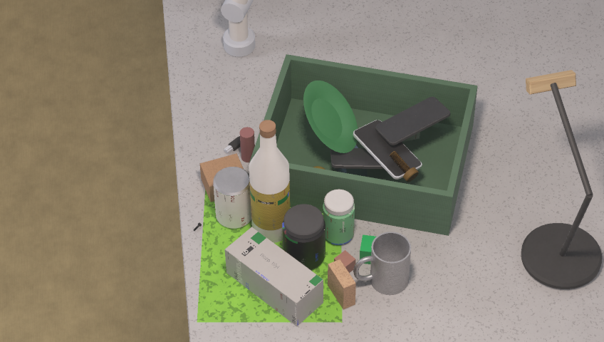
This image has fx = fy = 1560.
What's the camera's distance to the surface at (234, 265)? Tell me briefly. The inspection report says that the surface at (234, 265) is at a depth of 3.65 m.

No need to estimate: it's 3.65 m.

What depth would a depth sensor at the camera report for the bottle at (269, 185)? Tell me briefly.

That's 3.6 m.

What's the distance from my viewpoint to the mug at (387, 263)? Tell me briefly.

Depth: 3.57 m.

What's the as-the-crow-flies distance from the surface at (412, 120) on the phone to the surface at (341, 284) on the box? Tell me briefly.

0.51 m

